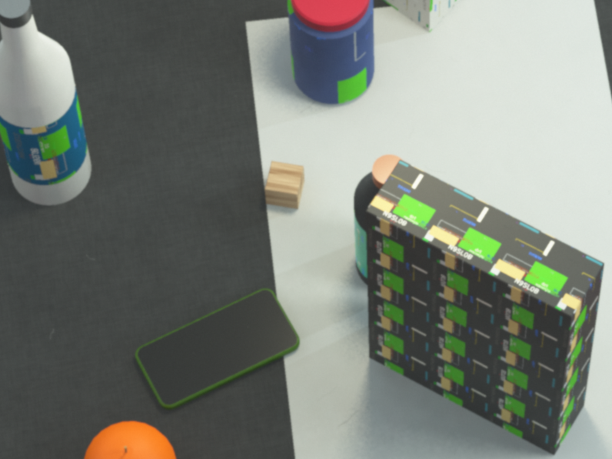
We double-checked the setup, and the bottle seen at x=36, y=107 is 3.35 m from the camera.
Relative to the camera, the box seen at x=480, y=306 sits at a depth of 3.15 m.
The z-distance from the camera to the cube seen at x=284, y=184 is 3.52 m.
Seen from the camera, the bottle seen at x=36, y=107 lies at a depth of 3.35 m.
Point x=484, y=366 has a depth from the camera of 3.29 m.
